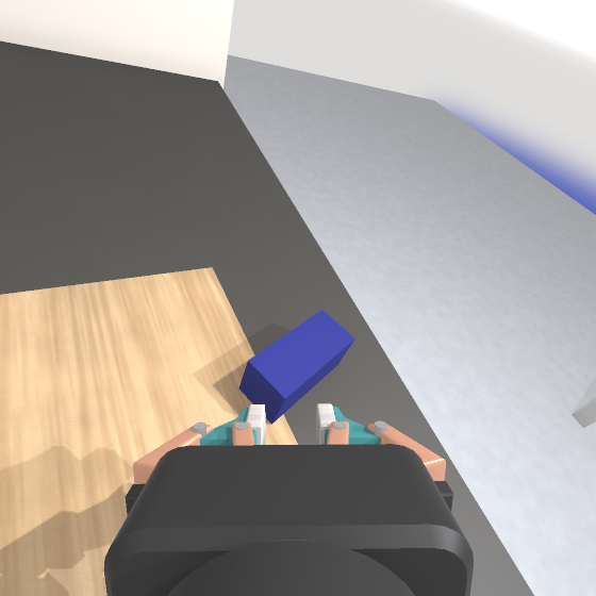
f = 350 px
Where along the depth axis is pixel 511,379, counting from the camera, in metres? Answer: The depth is 1.605 metres.
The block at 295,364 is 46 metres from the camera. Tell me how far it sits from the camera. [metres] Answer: That 46 metres doesn't fit this picture. I'd estimate 0.235 metres.
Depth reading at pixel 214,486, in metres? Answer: It's roughly 0.078 metres from the lens.
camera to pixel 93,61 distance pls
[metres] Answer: The depth is 0.575 metres.
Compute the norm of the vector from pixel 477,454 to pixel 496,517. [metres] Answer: Around 0.199 metres.
